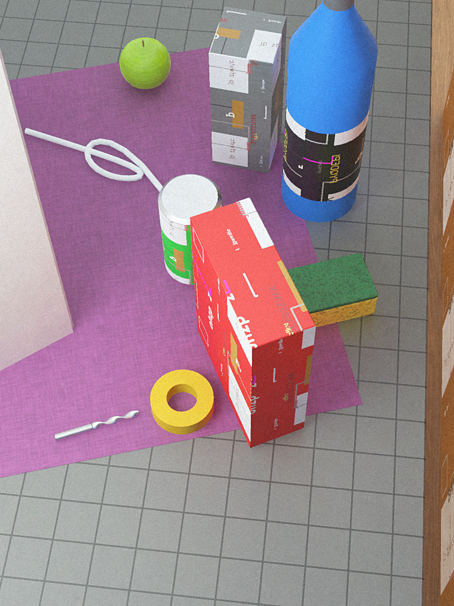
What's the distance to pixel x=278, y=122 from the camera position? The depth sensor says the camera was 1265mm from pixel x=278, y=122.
1265mm.

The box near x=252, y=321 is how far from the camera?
922mm.

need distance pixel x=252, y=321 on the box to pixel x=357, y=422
237mm.

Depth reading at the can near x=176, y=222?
1090mm.

